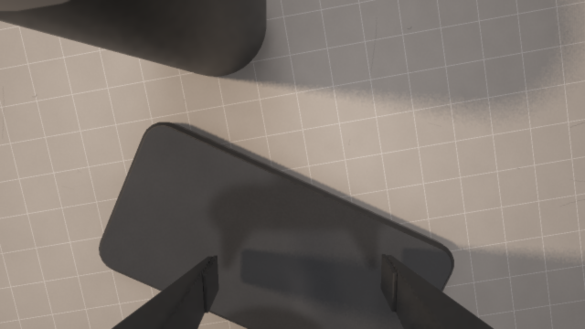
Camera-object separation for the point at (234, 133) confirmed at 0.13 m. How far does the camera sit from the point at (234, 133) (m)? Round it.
0.13
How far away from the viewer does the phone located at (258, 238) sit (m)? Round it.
0.13
